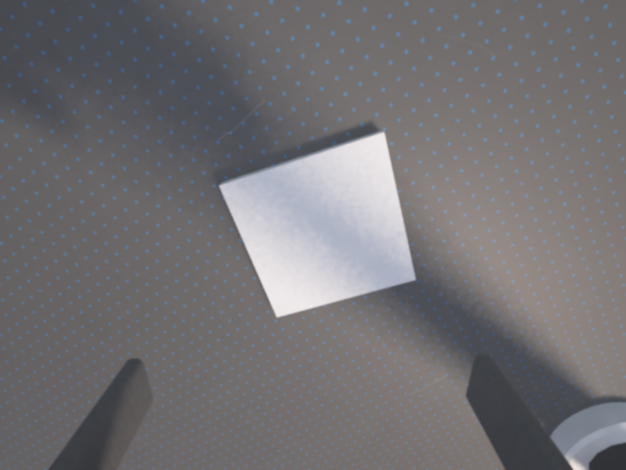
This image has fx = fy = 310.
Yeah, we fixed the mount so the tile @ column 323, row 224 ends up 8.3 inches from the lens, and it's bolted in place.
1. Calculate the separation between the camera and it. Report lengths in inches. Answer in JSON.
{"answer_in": 8.3}
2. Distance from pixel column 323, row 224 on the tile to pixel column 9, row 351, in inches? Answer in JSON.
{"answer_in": 11.3}
